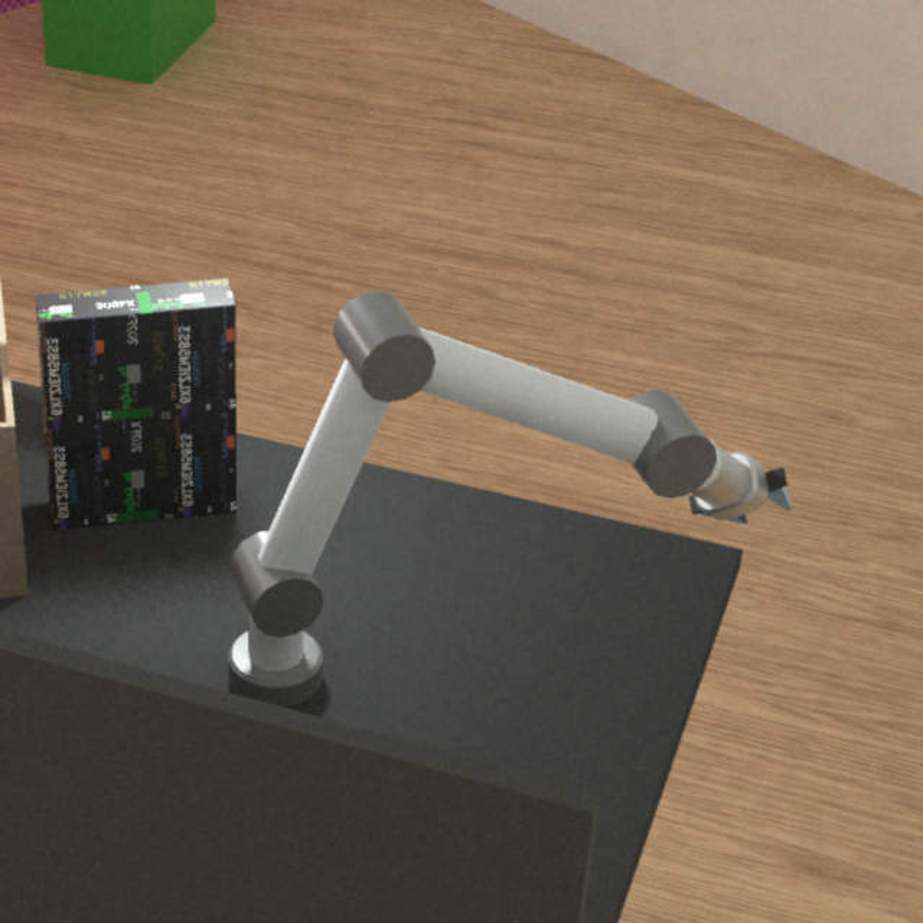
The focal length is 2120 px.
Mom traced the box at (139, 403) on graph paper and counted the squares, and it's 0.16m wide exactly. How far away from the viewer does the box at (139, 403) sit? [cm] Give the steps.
Physical size = 16.0 cm, as given
Endpoints: (44, 411), (235, 397)
Size in the image = √((235 − 44)² + (411 − 397)²) = 192 px
Distance from the camera = focal length × physical size ÷ size in the image = 2120 × 16.0 ÷ 192 = 176.7 cm
